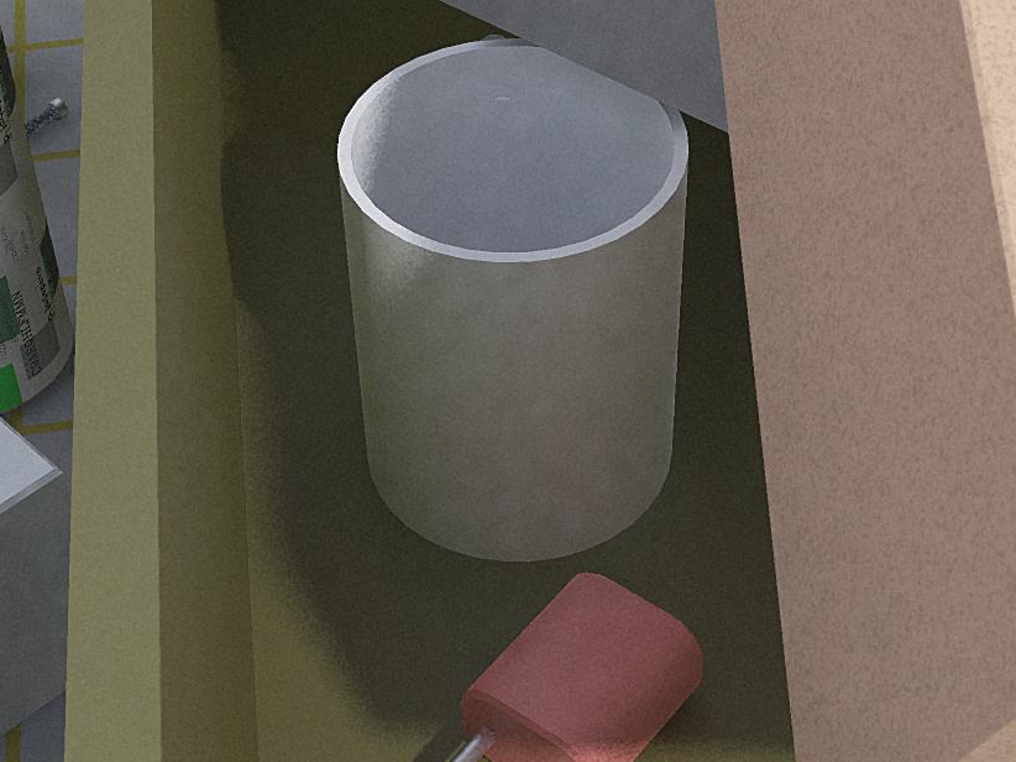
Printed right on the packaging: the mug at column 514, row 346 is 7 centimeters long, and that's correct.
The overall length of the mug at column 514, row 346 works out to 7 centimeters.
